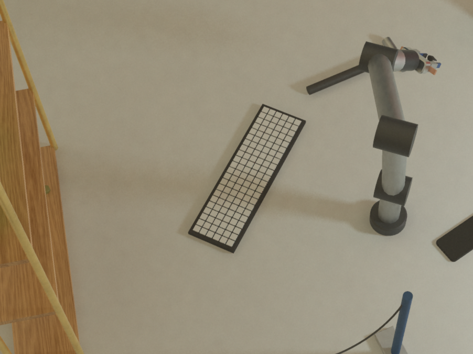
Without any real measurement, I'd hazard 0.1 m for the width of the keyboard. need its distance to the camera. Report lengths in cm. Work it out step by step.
True size ≈ 13.0 cm
Endpoints: (226, 166), (268, 189)
Size in pixels = √((268 - 226)² + (189 - 166)²) = 48 px
Focal length ≈ 1070 px
Distance = focal length · true size / size in pixels = 1070 · 13.0 / 48 = 289.8 cm
